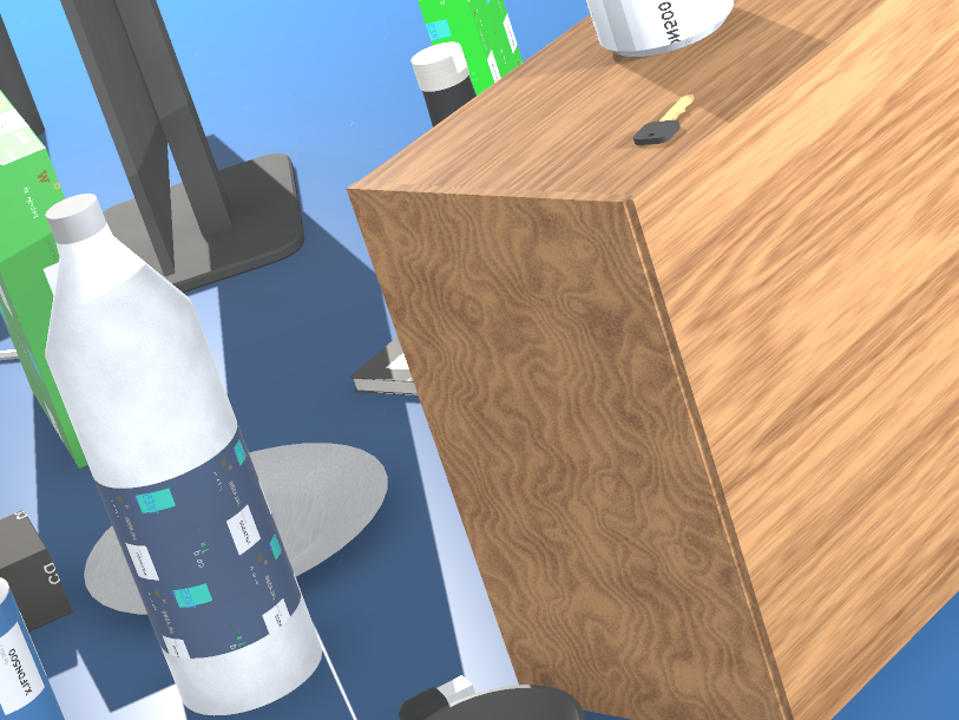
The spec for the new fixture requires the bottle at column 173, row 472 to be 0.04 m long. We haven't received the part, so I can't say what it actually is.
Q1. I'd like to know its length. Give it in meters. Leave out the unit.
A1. 0.32

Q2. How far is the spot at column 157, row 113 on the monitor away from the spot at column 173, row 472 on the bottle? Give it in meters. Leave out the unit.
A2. 0.75

